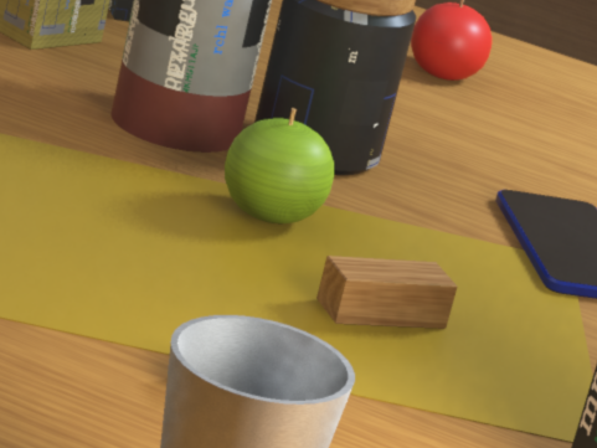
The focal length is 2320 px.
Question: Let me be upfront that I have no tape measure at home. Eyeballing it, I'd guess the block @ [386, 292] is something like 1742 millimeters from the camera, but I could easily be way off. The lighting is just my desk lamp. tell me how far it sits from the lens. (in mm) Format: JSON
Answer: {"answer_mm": 1312}

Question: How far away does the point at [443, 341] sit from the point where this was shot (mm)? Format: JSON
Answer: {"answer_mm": 1321}

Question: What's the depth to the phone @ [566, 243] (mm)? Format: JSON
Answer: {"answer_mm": 1486}

